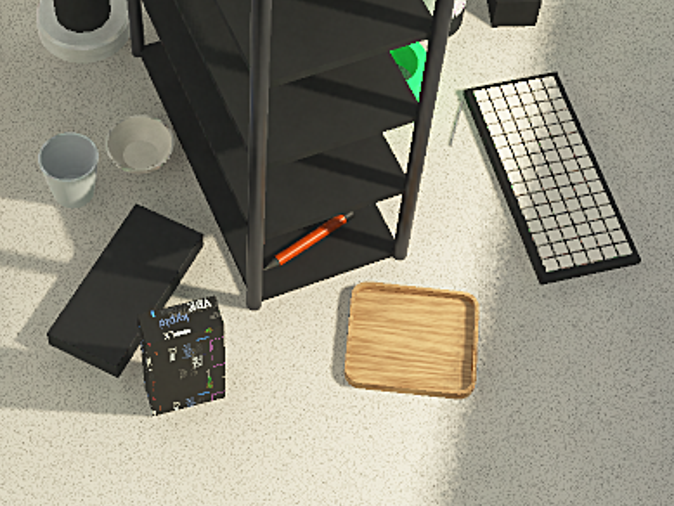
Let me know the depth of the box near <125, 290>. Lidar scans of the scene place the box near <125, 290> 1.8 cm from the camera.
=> Roughly 1.8 meters. The 1.8 cm figure must have the wrong number or unit.
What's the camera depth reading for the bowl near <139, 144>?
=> ~1.9 meters
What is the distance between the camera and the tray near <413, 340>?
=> ~1.8 meters
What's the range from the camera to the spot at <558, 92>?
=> ~2 meters
